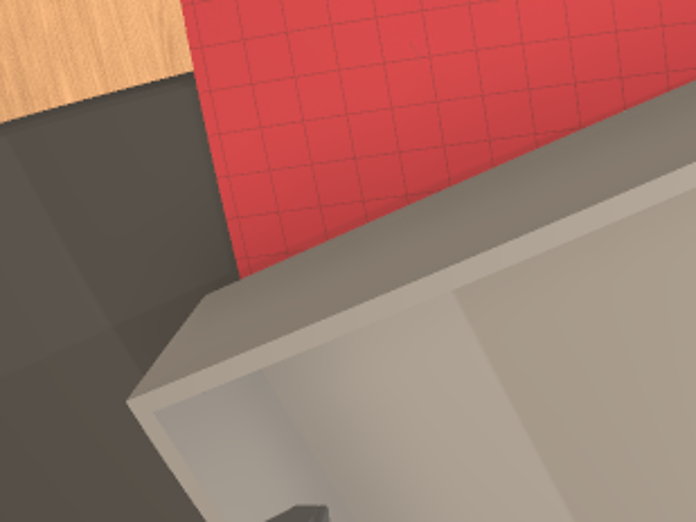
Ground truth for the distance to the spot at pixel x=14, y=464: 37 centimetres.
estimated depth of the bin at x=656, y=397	30.5 centimetres
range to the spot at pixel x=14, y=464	37 centimetres
